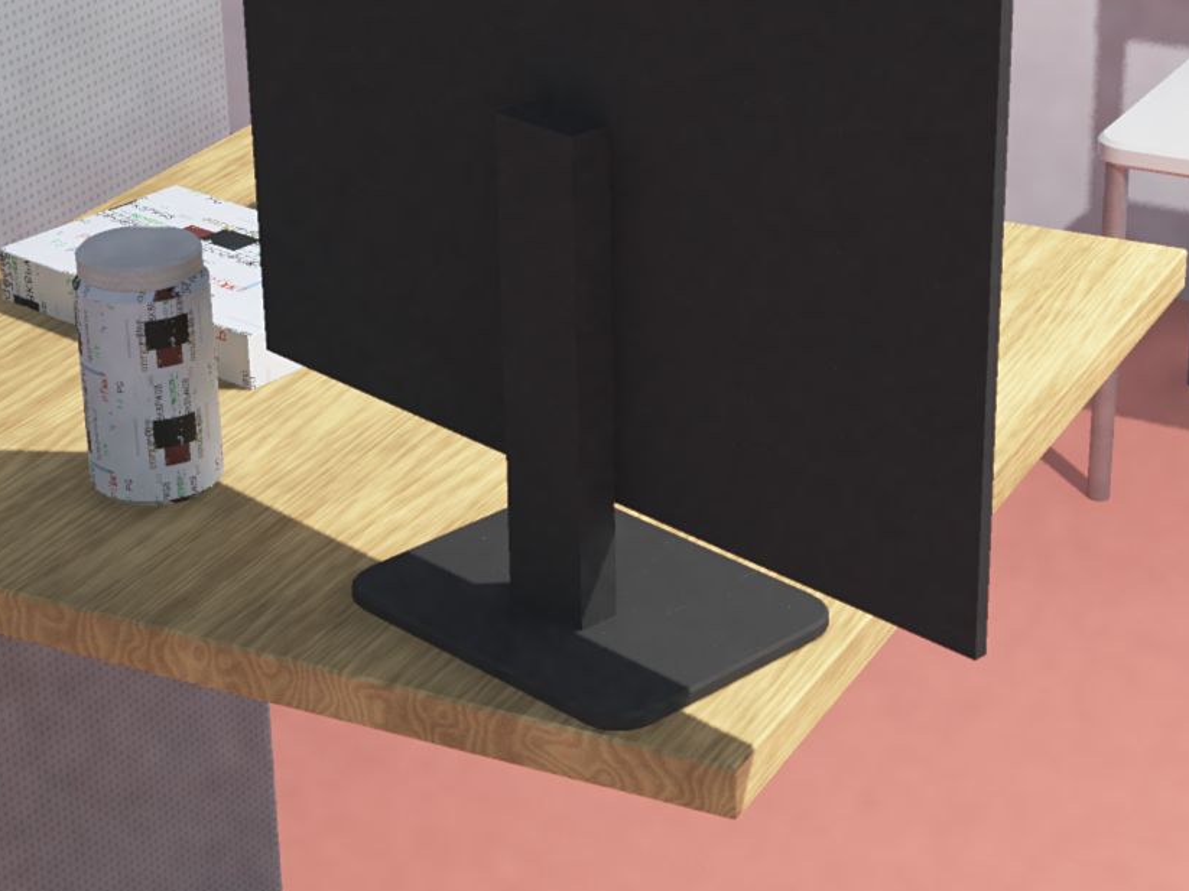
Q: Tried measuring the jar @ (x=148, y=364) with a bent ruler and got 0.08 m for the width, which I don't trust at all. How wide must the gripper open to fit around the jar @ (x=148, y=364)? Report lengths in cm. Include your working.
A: Distance ≈ 164.9 cm
Opposite edges: (80, 370), (215, 360)
Apparent span = sqrt((215 - 80)^2 + (370 - 360)^2) = 135 px
Focal length ≈ 2910 px
Actual span = distance * apparent span / focal length = 164.9 * 135 / 2910 = 7.7 cm
